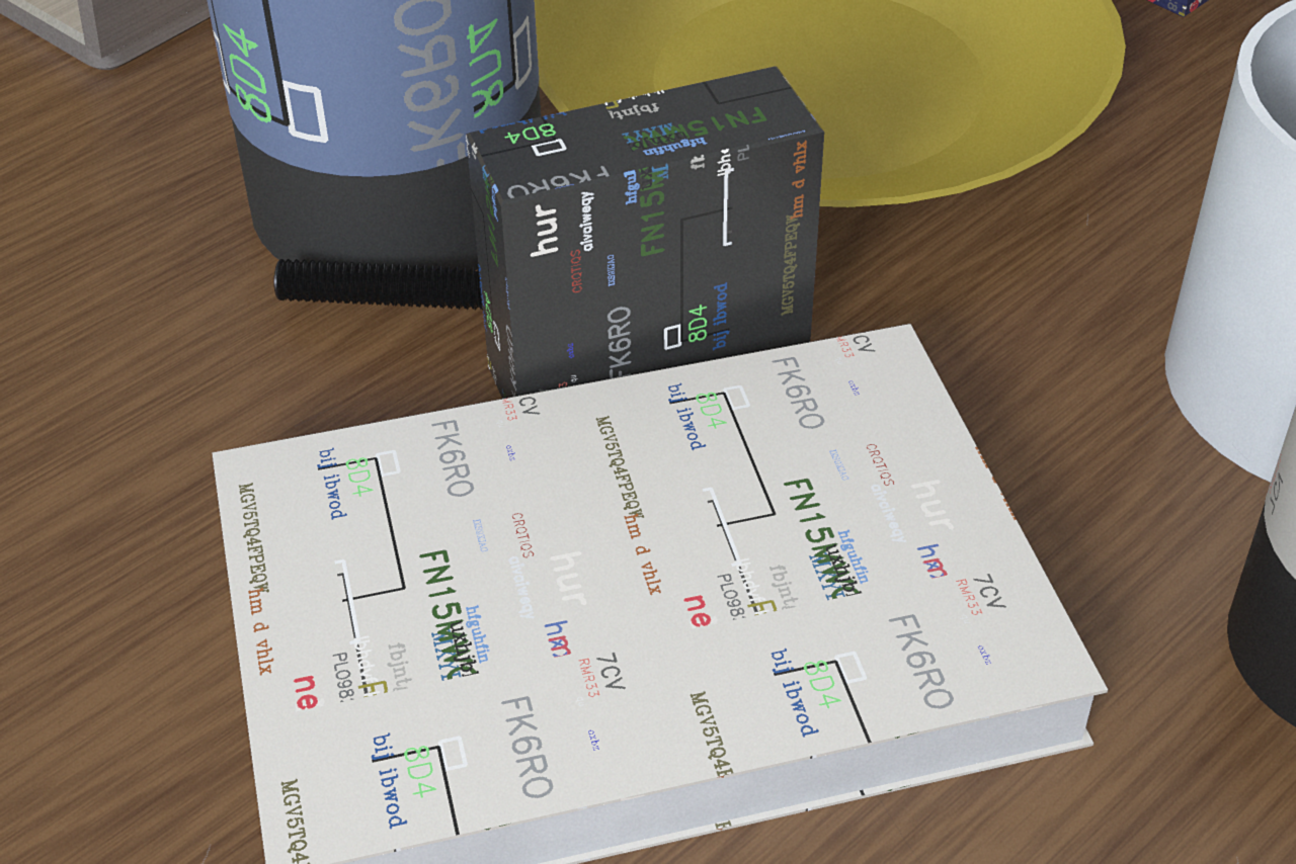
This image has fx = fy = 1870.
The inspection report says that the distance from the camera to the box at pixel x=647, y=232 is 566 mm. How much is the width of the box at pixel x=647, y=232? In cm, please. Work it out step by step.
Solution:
Depth ≈ 56.6 cm (from the question)
Edge pixels: (478, 262), (820, 199)
Apparent size = sqrt((820 - 478)^2 + (262 - 199)^2) = 348 px
Actual size = depth * apparent size / focal length = 56.6 * 348 / 1870 = 10.5 cm
